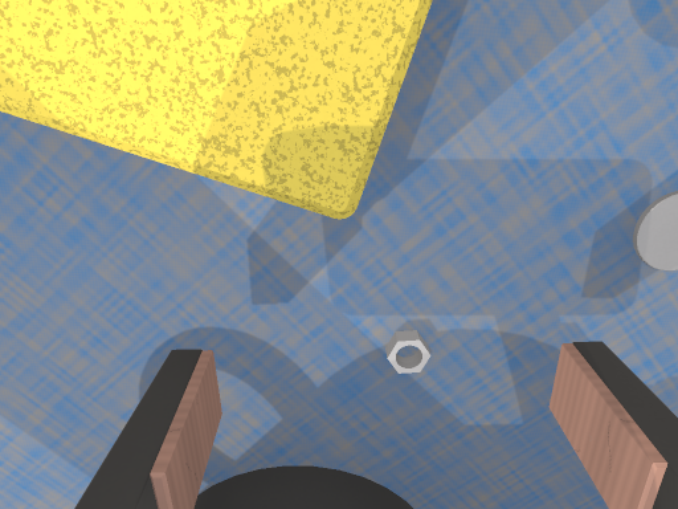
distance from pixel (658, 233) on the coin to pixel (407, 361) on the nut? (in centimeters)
6.8 cm
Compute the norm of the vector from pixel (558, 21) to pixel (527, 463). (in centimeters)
11.8 cm
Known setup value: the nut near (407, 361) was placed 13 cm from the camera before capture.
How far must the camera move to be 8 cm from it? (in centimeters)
5 cm
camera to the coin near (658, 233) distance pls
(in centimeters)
11.7 cm
